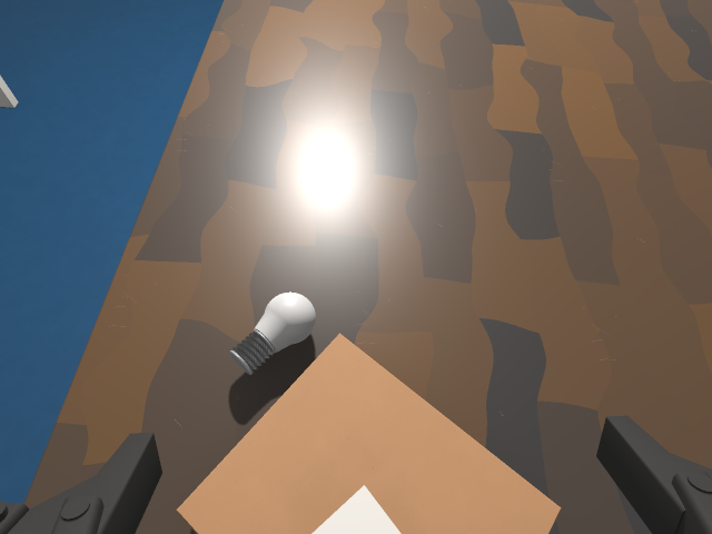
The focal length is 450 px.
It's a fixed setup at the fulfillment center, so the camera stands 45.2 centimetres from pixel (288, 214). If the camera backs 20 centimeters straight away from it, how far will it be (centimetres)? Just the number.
65.2
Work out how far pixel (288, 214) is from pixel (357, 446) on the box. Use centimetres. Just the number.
24.3
